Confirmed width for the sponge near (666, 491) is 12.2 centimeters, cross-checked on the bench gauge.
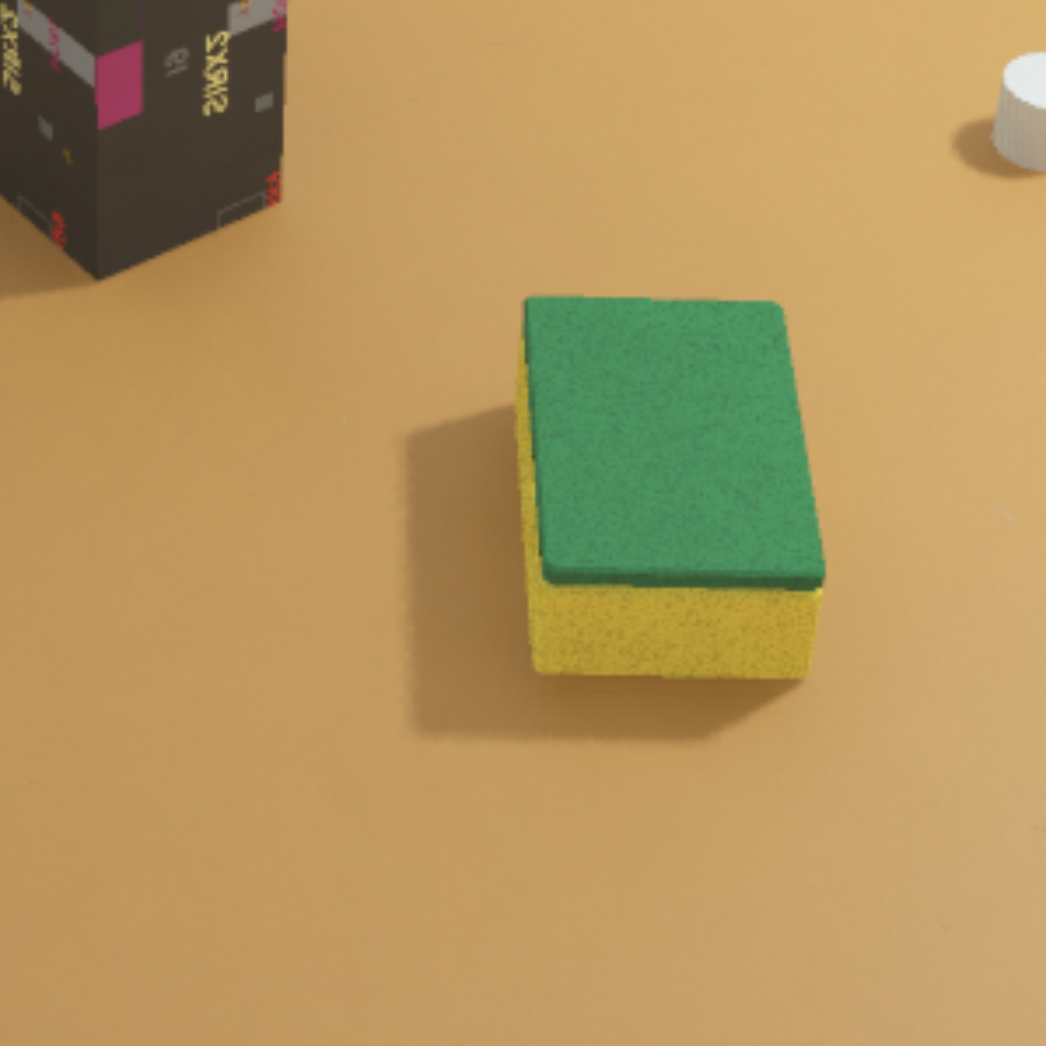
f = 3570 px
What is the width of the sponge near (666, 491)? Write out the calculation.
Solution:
True size = 12.2 cm (your figure)
There's nothing to calculate: the width is 12.2 cm.
